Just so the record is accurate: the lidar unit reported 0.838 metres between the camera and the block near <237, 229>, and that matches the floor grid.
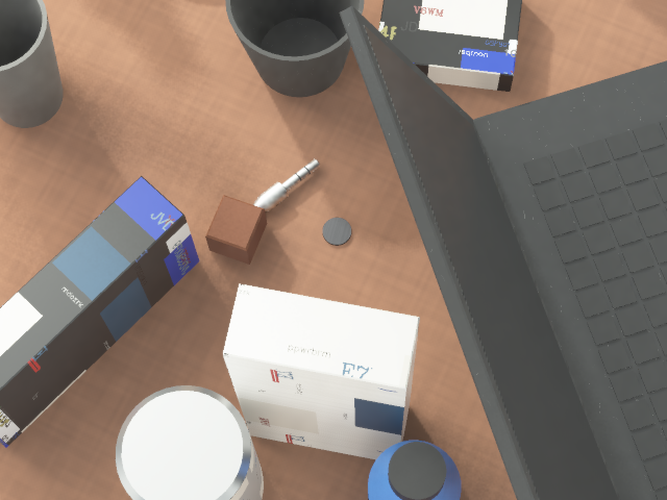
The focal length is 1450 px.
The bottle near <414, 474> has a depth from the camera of 0.682 metres.
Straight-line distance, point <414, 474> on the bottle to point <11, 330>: 0.233 metres.
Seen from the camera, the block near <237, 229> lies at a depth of 0.838 metres.
